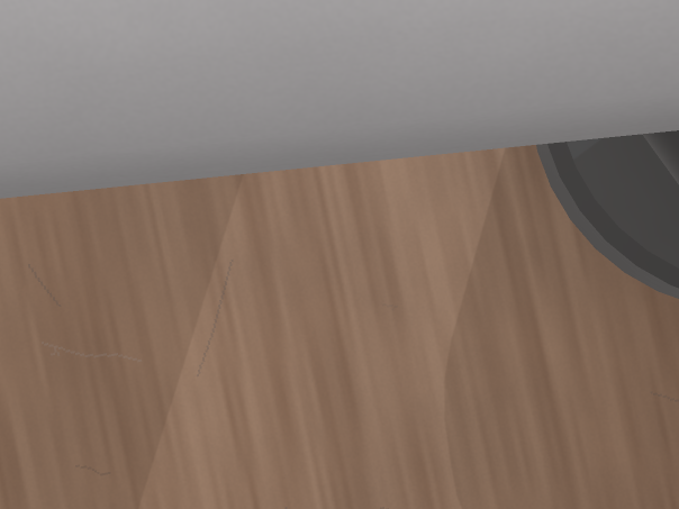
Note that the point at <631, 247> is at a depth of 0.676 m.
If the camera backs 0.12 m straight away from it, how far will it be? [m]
0.796 m
